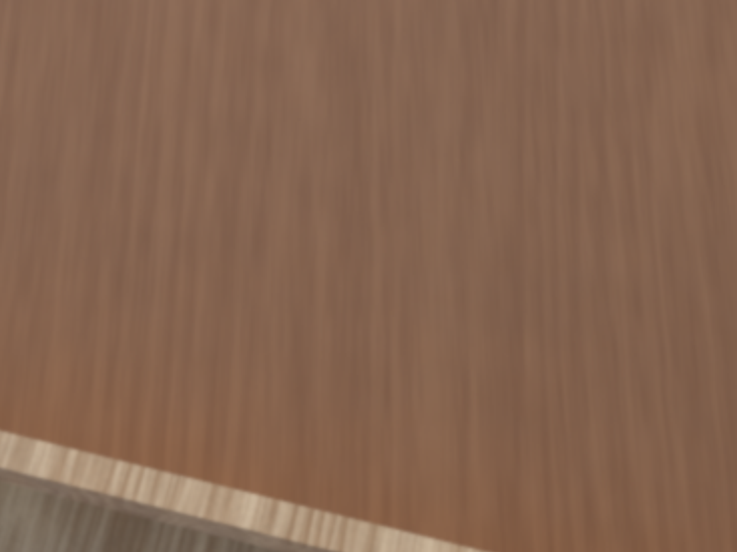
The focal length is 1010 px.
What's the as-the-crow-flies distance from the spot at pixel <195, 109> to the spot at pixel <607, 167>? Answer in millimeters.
80 millimeters
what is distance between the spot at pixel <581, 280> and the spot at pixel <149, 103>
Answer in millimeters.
88 millimeters
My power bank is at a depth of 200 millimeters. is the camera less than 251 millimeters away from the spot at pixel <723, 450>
yes
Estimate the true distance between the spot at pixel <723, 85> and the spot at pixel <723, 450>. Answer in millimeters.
74 millimeters
